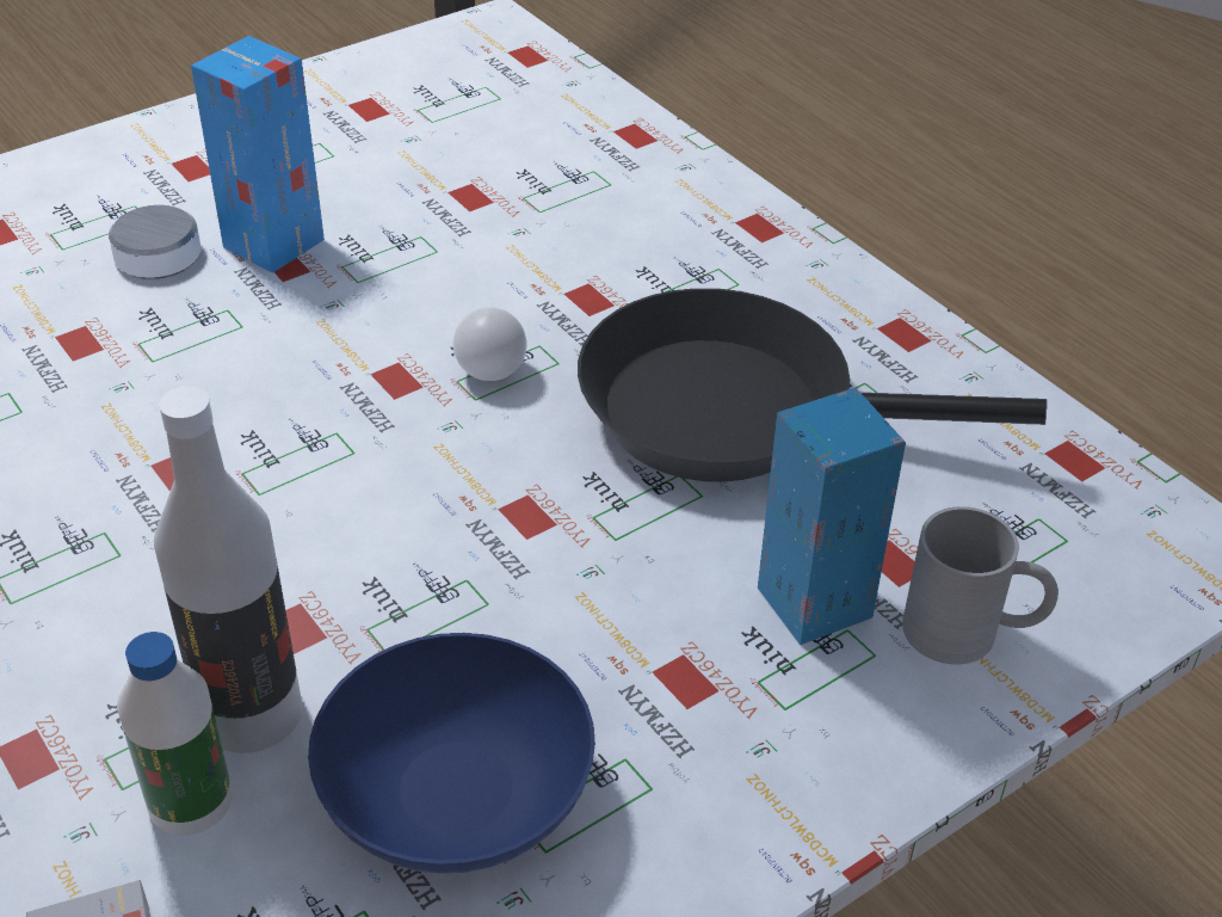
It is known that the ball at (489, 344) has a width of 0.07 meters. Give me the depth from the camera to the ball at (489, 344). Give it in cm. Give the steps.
Actual span ≈ 7.0 cm (given)
Opposite edges: (454, 343), (525, 343)
Span in pixels = 525 − 454 = 71 px
Focal length ≈ 1610 px
Distance from the camera = focal length × actual span ÷ span in pixels = 1610 × 7.0 ÷ 71 = 158.7 cm
